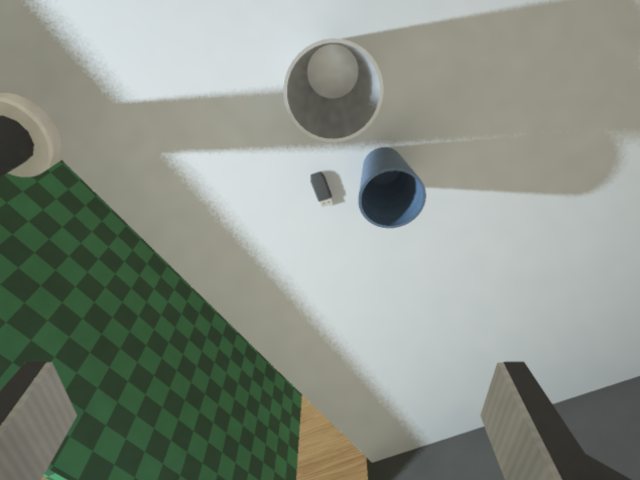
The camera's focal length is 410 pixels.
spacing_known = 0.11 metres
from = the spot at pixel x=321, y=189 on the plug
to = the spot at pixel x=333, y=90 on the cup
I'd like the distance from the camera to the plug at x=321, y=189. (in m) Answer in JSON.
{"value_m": 0.48}
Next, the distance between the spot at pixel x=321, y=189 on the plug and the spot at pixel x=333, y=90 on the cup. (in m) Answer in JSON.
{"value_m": 0.11}
